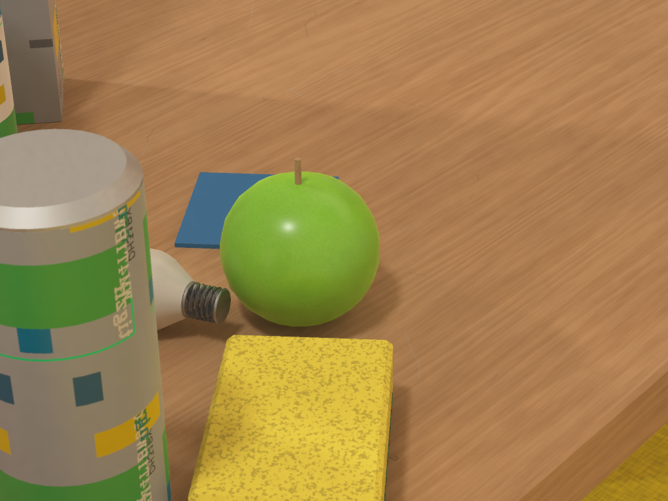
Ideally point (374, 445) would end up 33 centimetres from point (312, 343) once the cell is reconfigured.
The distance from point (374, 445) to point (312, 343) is 6 centimetres.
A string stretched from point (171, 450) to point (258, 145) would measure 22.8 centimetres.
